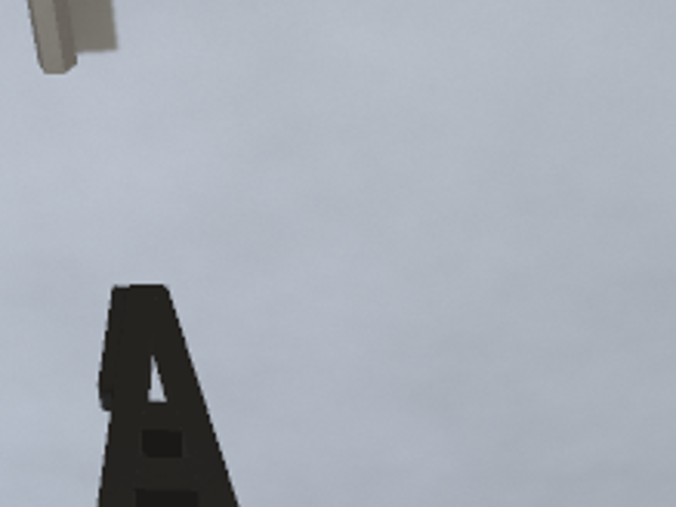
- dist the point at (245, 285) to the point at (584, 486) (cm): 13.5
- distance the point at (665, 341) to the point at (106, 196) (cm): 14.6
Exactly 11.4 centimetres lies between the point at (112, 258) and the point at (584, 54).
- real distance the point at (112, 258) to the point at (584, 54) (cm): 11.4
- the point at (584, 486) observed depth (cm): 29.5
